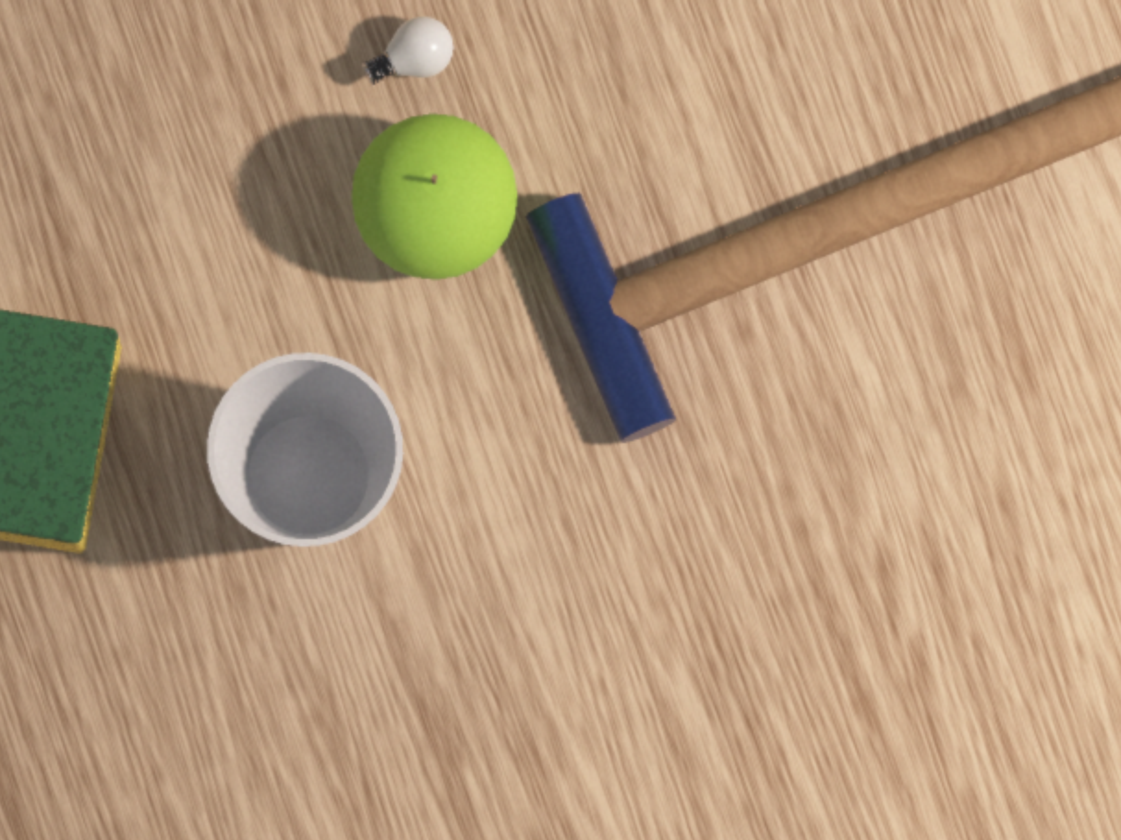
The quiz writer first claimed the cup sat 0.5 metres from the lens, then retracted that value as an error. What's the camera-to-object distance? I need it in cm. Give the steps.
Real size ~ 8.5 cm
Edges: (207, 449), (401, 449)
Apparent size = 401 - 207 = 194 px
Focal length ~ 6260 px
Distance = focal length * real size / apparent size = 6260 * 8.5 / 194 = 274.3 cm
